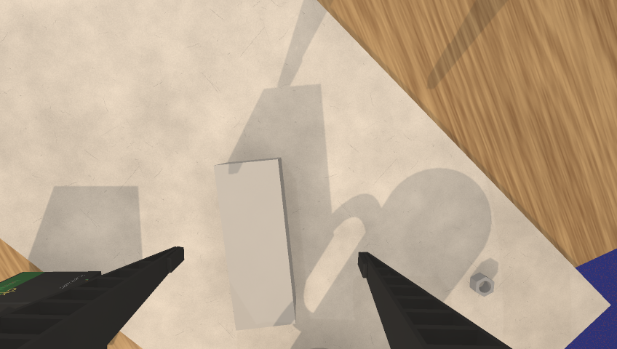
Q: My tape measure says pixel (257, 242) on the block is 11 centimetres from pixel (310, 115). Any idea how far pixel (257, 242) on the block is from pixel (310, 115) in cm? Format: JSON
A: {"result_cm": 11}
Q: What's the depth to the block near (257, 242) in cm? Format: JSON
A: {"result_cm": 19}
